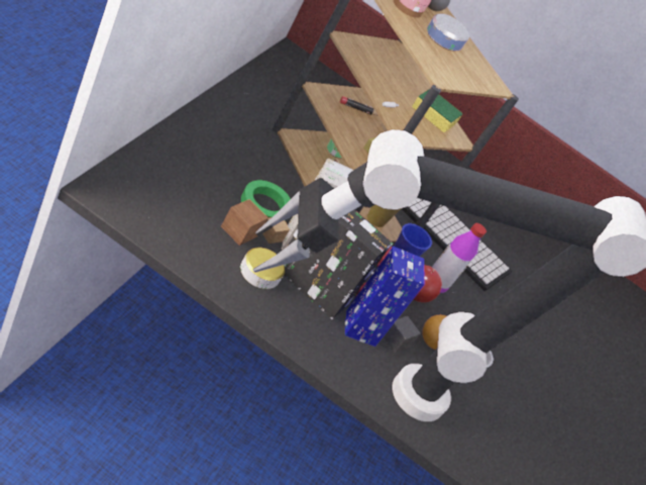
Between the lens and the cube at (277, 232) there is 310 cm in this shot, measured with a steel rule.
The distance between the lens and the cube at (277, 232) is 310 cm.
